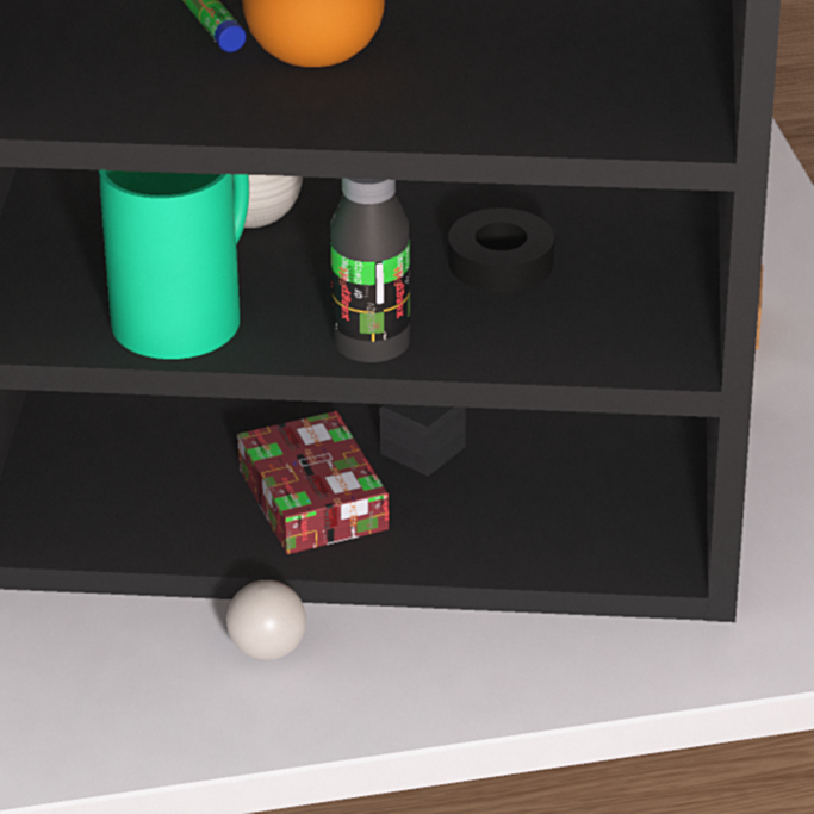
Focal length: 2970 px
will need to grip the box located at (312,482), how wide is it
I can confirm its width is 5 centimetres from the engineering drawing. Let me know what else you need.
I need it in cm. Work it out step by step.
Real span ≈ 5.0 cm (as stated)
So the width is 5.0 cm.
